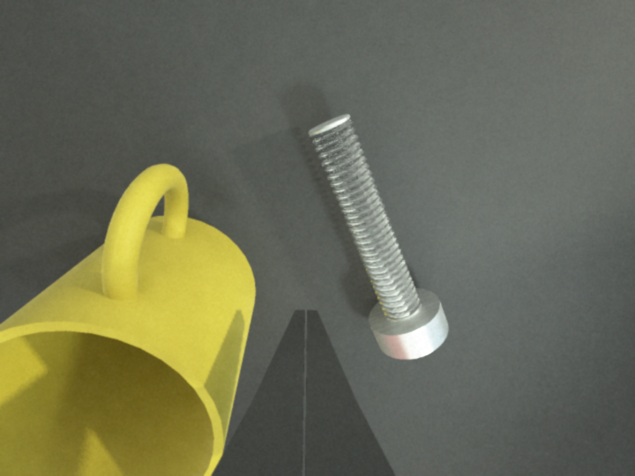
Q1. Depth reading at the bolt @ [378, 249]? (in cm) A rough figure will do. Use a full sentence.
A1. The bolt @ [378, 249] sits 18 centimetres from the camera.

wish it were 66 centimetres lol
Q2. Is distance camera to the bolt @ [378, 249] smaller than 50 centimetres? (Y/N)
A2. Y.

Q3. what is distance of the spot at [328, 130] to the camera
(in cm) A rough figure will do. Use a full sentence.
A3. The depth at the spot at [328, 130] is 16 centimetres.

